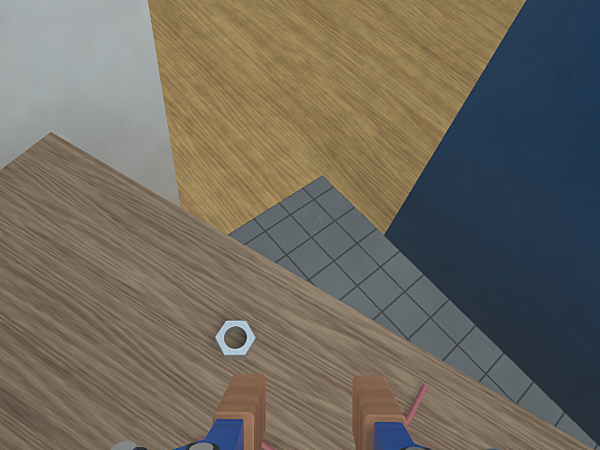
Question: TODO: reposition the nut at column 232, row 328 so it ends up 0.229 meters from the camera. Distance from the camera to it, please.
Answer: Roughly 0.329 meters

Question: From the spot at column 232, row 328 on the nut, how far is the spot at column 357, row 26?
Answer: Roughly 1.863 meters

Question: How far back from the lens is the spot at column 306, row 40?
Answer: Roughly 1.8 meters

